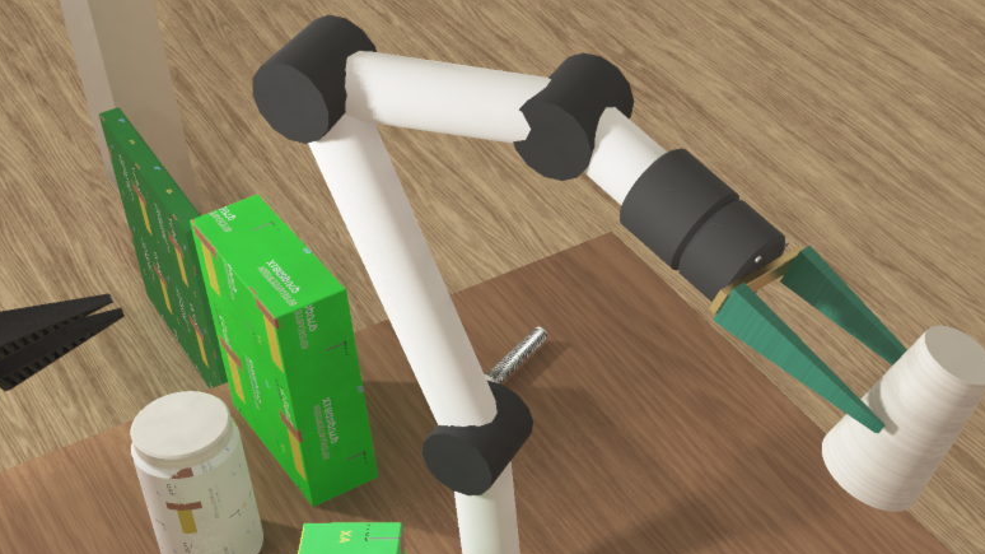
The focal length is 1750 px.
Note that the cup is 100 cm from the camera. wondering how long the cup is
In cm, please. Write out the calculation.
Distance from the camera = 100.0 cm (from the question)
Endpoints: (852, 495), (961, 332)
Apparent size = √((961 − 852)² + (495 − 332)²) = 196 px
Actual size = distance from the camera × apparent size ÷ focal length = 100.0 × 196 ÷ 1750 = 11.2 cm
